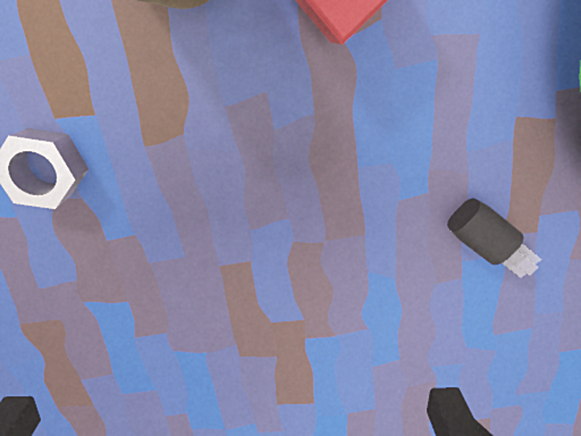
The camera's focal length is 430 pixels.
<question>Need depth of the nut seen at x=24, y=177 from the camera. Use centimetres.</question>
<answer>Its depth is about 16.5 cm.</answer>
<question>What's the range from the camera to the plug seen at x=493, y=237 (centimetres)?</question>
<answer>Its depth is about 17.6 cm.</answer>
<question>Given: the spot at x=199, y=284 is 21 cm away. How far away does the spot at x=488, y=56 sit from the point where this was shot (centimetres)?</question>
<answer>It's 17.4 cm away.</answer>
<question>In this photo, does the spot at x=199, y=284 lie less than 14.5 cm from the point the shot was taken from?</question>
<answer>No.</answer>
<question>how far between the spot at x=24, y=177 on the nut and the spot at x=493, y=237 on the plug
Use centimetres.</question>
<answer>I get 20 cm.</answer>
